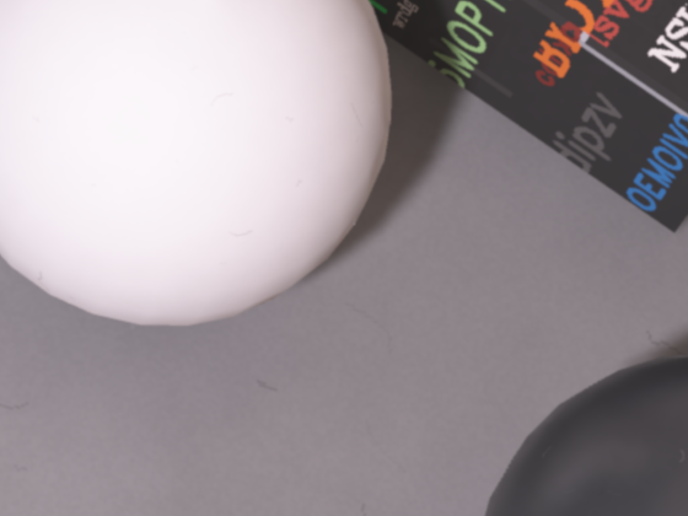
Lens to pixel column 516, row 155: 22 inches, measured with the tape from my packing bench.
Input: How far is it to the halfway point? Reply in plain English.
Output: That comes to 11 inches.
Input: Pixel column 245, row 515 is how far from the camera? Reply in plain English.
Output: The range from the camera to pixel column 245, row 515 is 21 inches.
